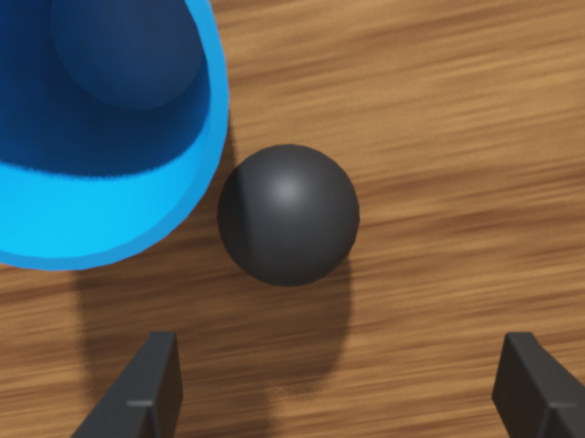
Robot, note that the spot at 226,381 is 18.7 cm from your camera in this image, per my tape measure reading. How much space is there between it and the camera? 18.7 cm
